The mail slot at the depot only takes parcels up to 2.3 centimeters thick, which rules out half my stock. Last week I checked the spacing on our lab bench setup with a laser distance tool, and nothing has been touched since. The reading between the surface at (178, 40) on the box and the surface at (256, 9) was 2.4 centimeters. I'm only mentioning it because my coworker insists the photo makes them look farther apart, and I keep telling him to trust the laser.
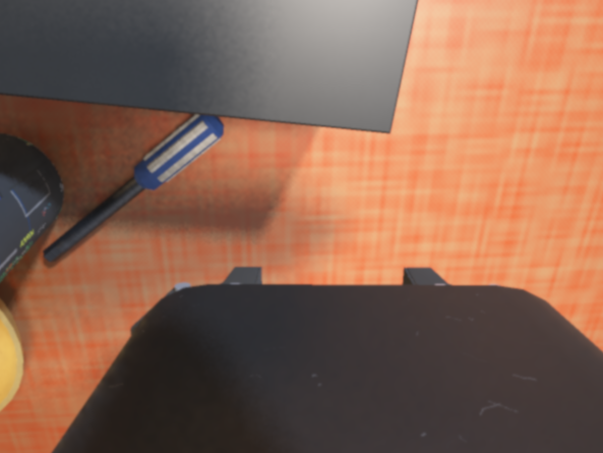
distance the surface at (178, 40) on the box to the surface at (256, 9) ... 2.4 centimeters
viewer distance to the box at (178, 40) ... 13.9 centimeters
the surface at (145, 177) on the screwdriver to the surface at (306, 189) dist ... 8.3 centimeters
